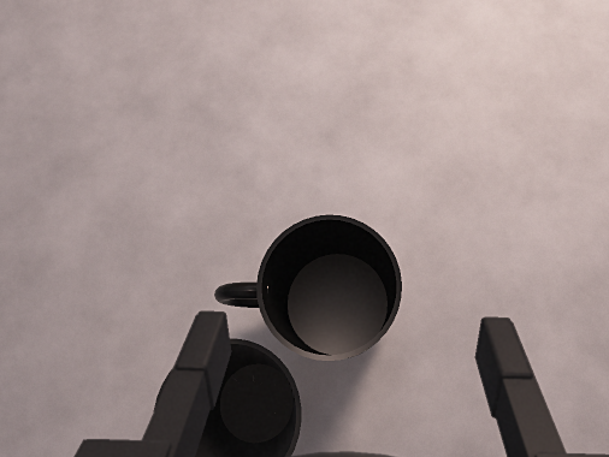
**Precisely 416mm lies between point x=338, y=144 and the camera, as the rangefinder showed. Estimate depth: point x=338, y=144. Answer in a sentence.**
The distance from the camera to point x=338, y=144 is 416mm.

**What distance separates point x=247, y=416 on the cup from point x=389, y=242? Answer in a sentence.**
As the crow flies, point x=247, y=416 on the cup to point x=389, y=242 is 166mm.

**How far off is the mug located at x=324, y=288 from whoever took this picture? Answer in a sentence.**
Along the camera's viewing axis, the mug located at x=324, y=288 is 384mm out.

